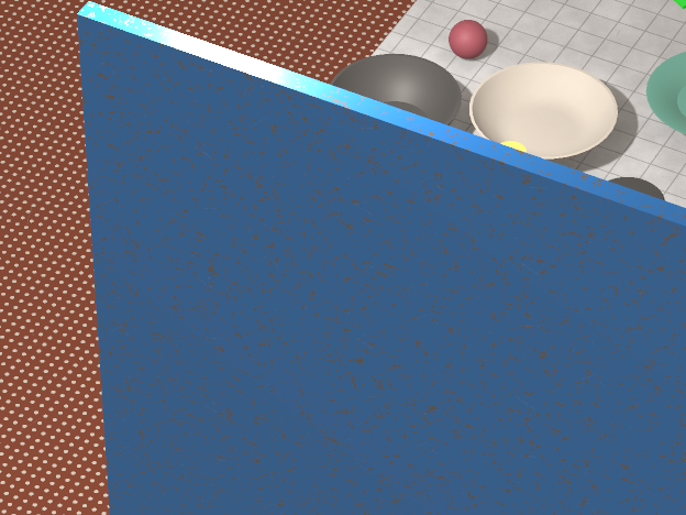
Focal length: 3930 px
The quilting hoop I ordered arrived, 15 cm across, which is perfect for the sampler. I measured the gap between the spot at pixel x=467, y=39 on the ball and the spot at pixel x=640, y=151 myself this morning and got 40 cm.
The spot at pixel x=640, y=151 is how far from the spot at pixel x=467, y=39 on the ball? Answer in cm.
40 cm.
